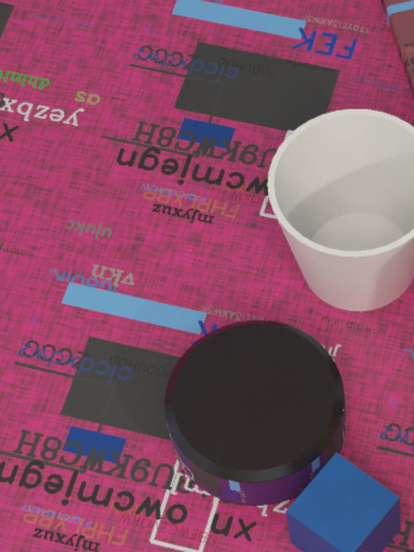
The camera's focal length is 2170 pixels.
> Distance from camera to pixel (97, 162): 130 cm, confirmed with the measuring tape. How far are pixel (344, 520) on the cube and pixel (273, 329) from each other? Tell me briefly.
12 cm
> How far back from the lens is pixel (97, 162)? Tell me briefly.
The stated value is 130 cm.
